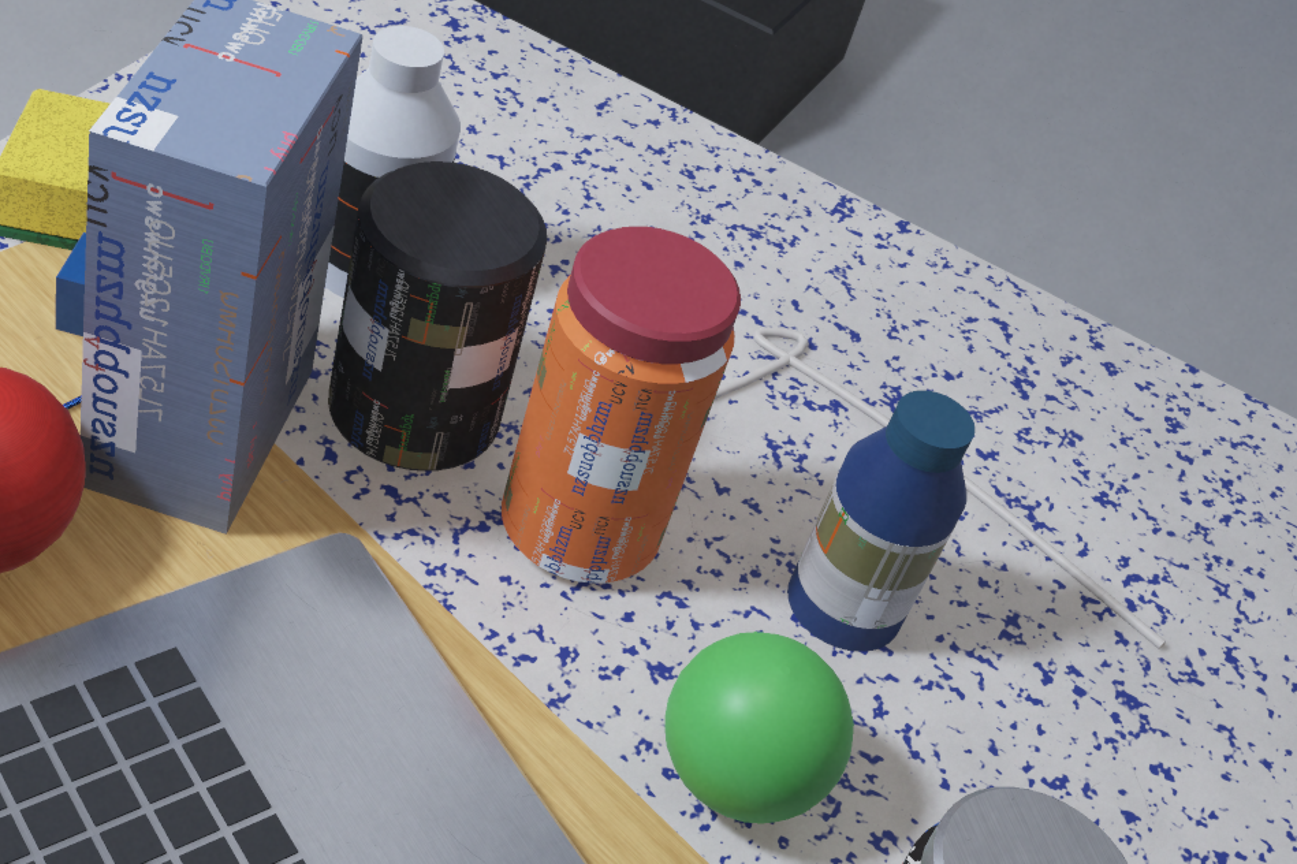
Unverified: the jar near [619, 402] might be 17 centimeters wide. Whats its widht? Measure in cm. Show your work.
Depth ~ 65.7 cm
Endpoints: (535, 382), (702, 427)
Size in pixels = sqrt((702 - 535)**2 + (427 - 382)**2) = 173 px
Focal length ~ 1780 px
True size = depth * size in pixels / focal length = 65.7 * 173 / 1780 = 6.4 cm
